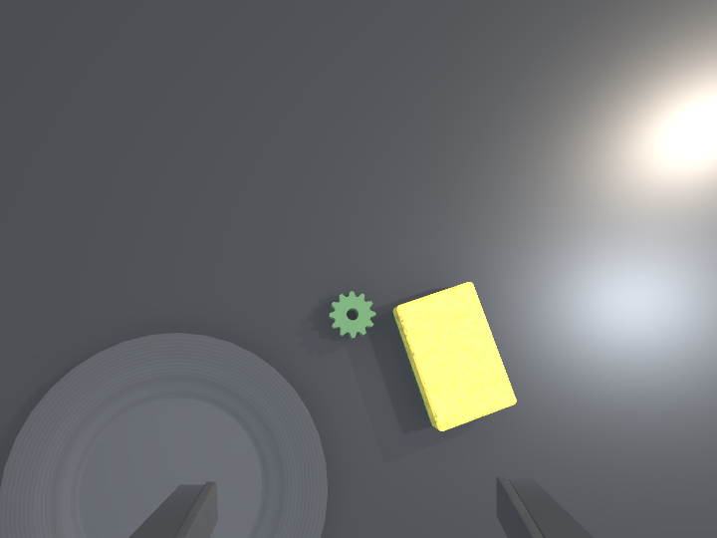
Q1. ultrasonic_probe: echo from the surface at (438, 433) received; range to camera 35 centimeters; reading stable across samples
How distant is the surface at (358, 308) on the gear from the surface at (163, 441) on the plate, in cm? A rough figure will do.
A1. Around 16 centimeters.

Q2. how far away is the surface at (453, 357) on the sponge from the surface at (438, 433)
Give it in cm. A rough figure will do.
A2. Around 6 centimeters.

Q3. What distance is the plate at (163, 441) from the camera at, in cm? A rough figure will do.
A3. Around 33 centimeters.

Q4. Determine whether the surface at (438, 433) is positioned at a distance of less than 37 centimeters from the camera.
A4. Yes.

